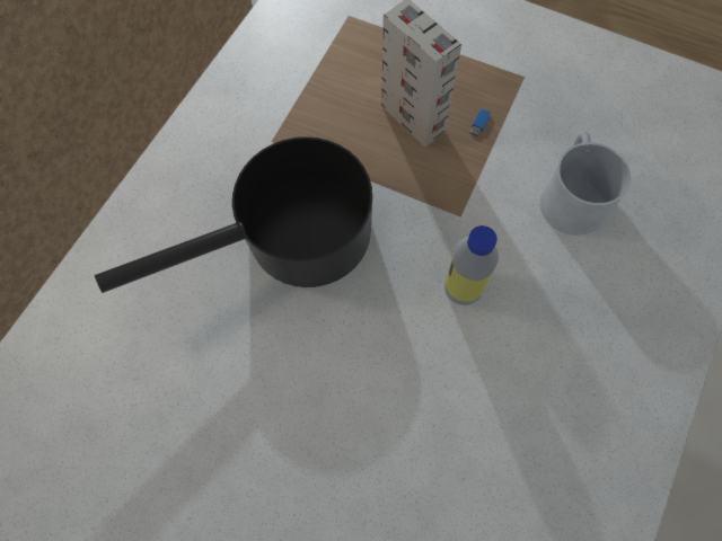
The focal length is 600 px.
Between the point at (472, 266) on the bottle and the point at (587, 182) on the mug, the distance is 28cm.
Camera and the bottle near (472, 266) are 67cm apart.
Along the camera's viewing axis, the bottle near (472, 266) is 67cm out.
